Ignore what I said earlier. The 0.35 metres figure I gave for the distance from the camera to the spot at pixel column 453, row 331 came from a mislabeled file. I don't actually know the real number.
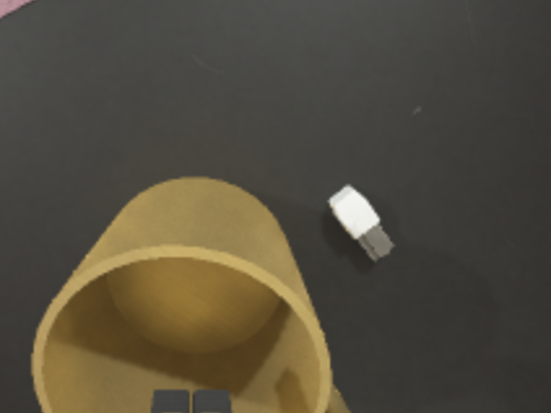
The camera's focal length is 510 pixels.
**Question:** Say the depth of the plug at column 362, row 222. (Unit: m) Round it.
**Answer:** 0.21

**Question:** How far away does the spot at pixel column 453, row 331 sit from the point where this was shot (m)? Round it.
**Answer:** 0.25

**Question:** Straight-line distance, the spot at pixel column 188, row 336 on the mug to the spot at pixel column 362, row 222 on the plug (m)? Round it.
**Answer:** 0.1

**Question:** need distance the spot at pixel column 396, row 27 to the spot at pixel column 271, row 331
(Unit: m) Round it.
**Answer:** 0.14

